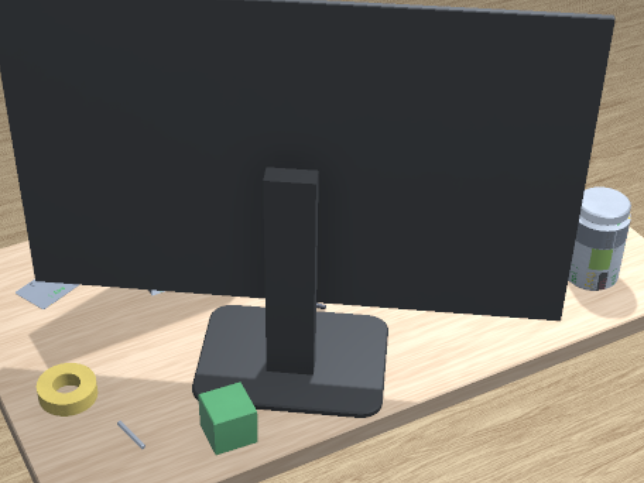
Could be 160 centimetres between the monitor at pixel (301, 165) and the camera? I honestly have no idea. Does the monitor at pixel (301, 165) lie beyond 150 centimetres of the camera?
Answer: No
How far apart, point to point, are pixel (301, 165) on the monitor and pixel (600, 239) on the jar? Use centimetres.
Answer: Approx. 44 centimetres
